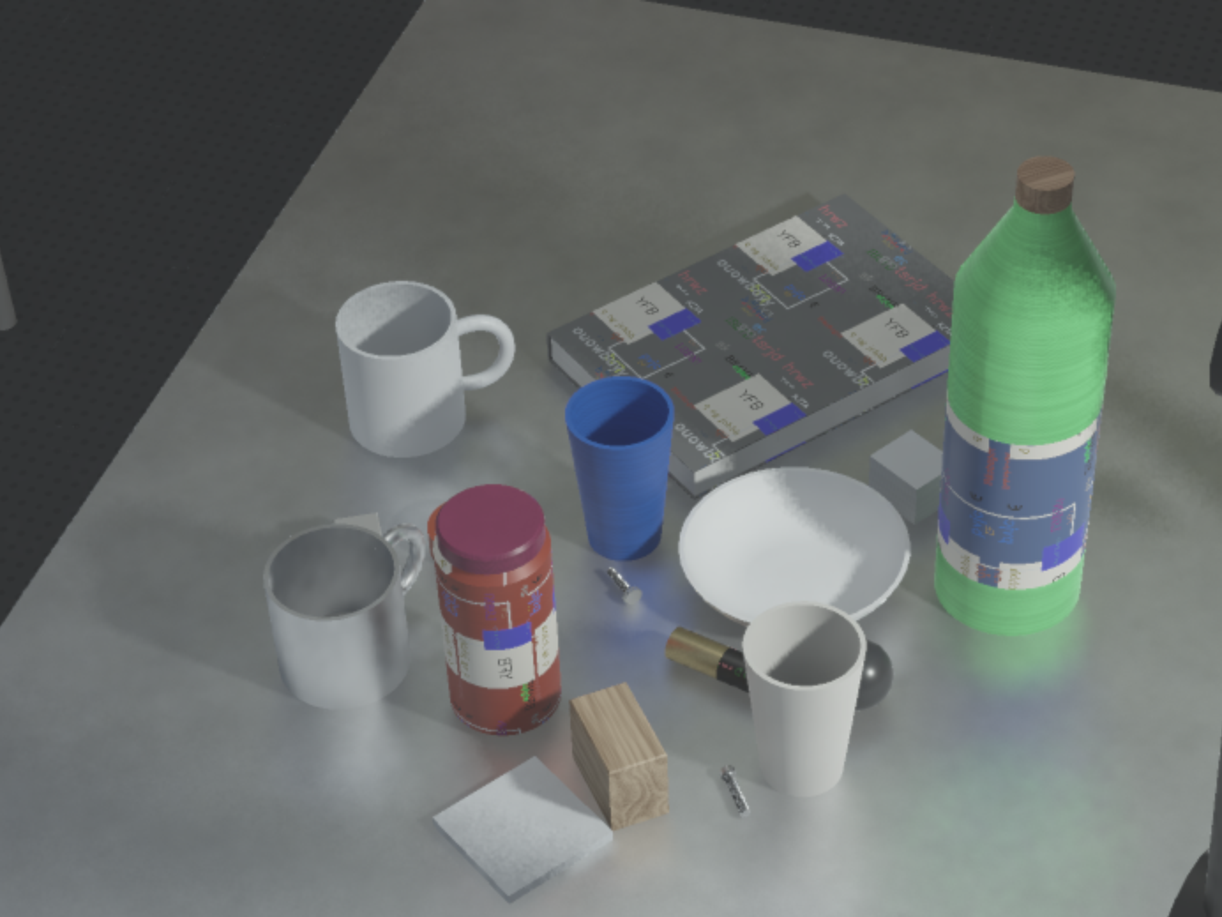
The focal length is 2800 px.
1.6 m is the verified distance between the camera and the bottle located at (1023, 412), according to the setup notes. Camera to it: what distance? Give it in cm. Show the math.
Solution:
Distance from the camera = 160.0 cm, as given
Answer: 160.0 cm
